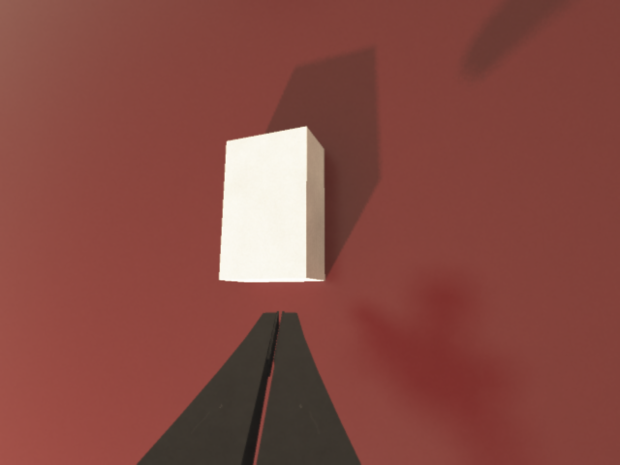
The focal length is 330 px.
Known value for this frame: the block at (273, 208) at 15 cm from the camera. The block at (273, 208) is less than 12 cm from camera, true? No.
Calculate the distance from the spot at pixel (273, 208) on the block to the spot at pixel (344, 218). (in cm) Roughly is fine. 4
